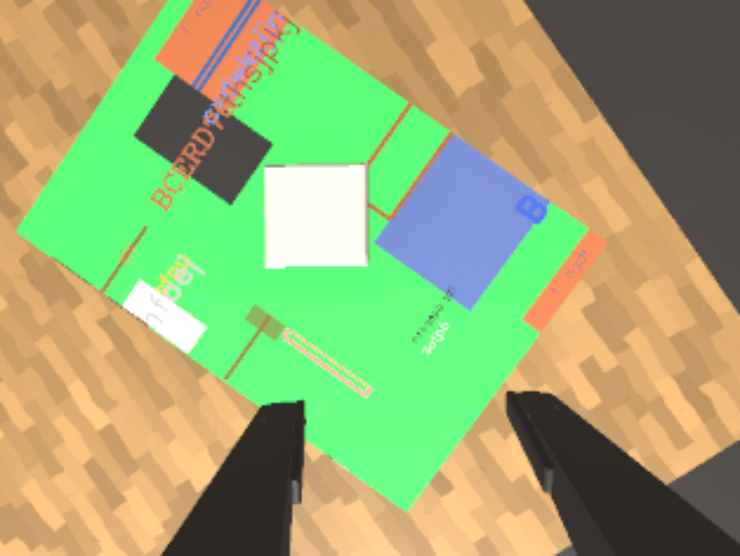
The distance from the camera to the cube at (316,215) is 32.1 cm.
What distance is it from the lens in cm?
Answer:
32.1 cm
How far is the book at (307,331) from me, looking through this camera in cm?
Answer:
About 37.3 cm
